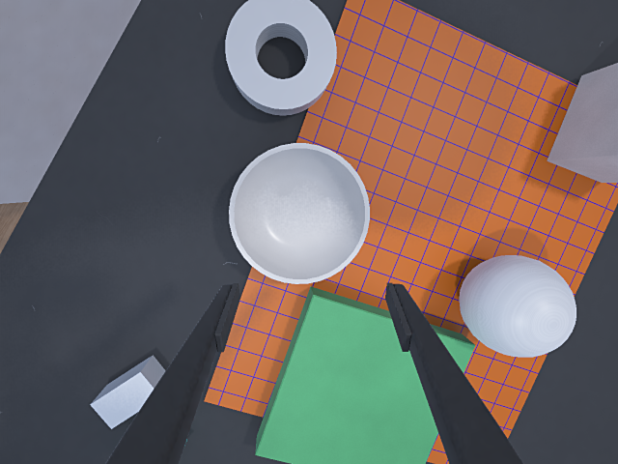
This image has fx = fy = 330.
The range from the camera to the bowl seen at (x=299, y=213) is 233 millimeters.
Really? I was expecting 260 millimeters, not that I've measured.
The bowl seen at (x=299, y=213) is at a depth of 233 millimeters.
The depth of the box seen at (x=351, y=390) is 238 millimeters.
